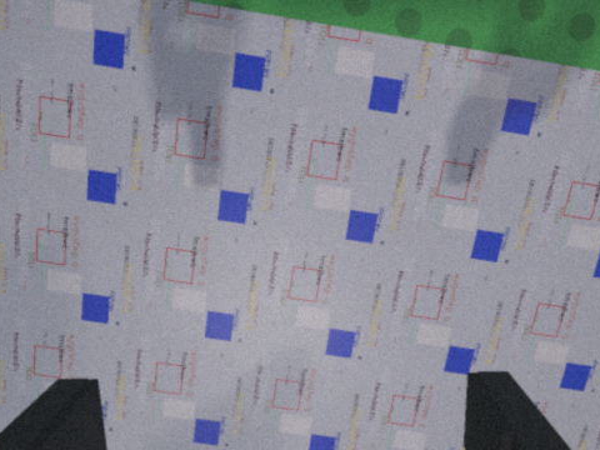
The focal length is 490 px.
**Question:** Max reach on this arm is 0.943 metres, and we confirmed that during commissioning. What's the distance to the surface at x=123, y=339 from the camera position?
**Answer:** approximately 0.226 metres

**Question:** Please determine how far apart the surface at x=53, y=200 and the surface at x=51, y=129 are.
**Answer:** approximately 0.03 metres

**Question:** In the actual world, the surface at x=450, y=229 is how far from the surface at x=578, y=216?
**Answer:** approximately 0.055 metres

